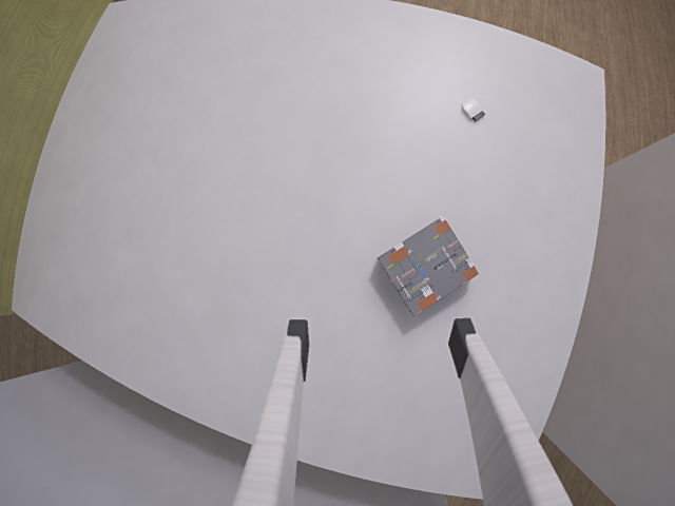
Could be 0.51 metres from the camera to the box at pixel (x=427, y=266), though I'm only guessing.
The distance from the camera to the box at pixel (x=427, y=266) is 0.408 metres.
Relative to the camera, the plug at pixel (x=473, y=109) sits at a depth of 0.44 metres.
